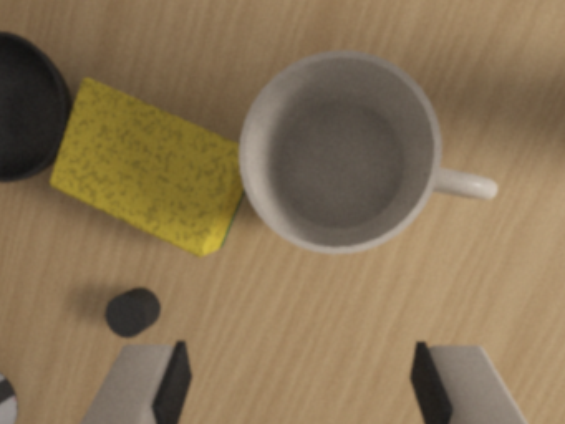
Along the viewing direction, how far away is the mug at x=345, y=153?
approximately 253 mm
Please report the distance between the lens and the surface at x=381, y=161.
approximately 249 mm
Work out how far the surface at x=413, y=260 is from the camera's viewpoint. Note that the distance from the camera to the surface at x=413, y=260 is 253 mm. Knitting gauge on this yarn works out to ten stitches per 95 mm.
253 mm
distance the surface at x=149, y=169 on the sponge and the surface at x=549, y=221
approximately 251 mm
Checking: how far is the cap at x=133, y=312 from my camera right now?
approximately 264 mm
